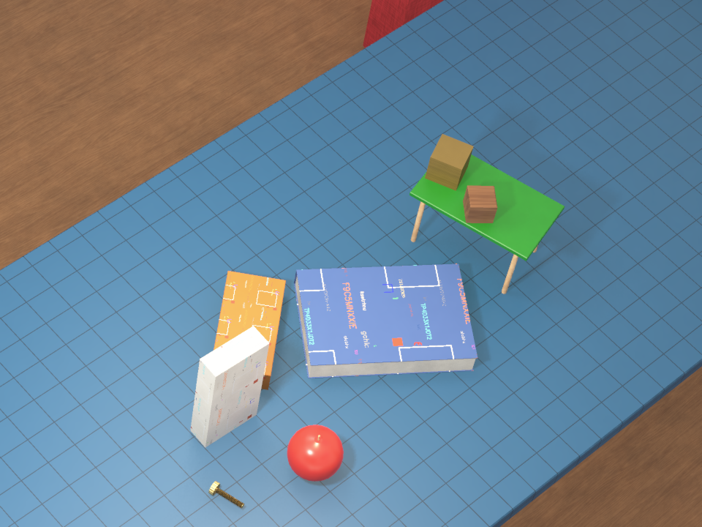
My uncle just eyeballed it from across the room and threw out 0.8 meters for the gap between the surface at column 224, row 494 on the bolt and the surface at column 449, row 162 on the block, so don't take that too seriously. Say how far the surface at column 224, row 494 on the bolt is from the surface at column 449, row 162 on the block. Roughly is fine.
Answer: About 0.6 meters.
